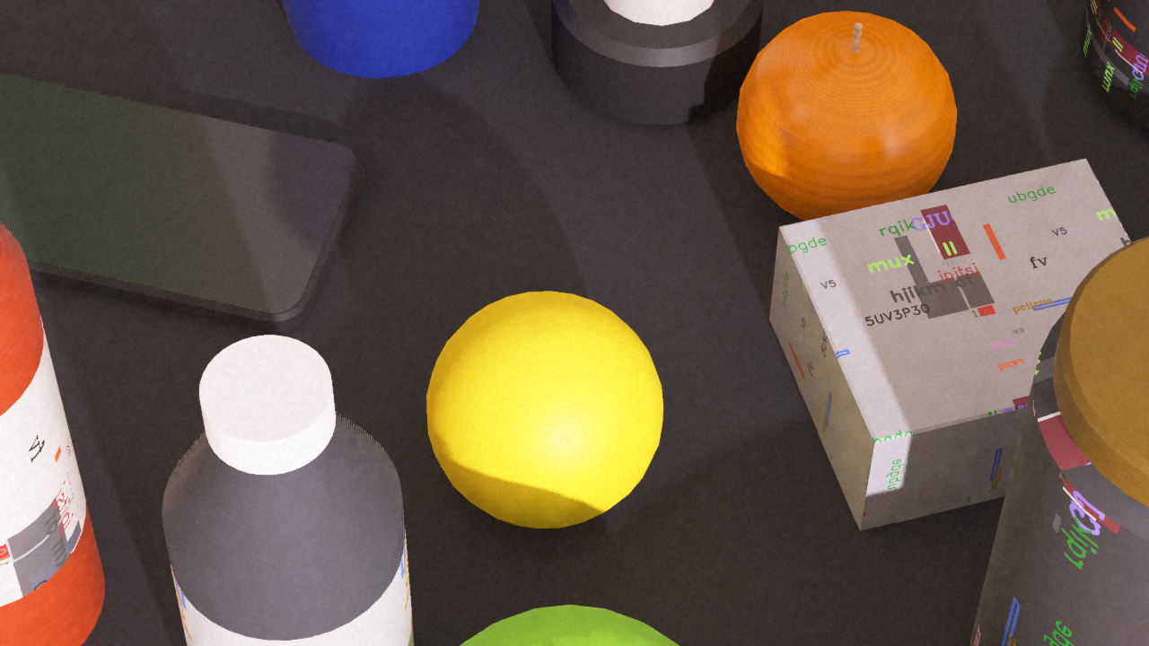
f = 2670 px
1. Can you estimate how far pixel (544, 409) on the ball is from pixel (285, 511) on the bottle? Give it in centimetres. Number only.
12.1
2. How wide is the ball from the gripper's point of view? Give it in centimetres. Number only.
6.5
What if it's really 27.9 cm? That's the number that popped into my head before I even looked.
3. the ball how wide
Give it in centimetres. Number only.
6.5
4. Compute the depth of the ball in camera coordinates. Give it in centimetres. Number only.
71.7
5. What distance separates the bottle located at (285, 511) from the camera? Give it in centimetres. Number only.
61.3
